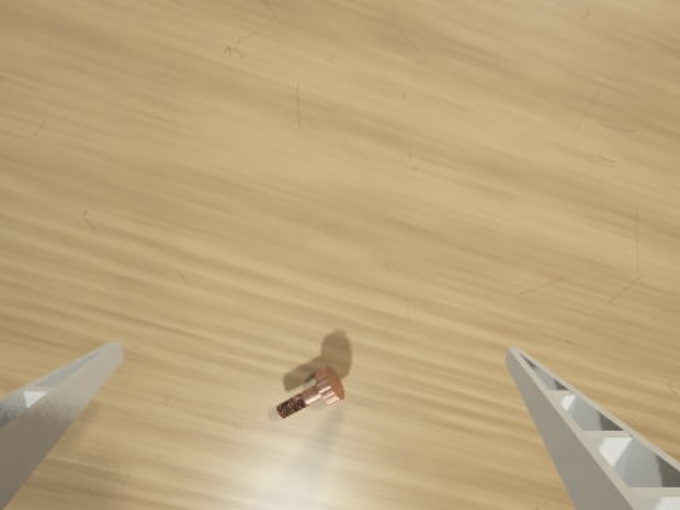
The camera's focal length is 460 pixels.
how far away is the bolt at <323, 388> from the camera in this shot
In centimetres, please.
22.9 cm.
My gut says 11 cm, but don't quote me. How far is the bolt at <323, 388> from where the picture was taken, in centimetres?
22.9 cm.
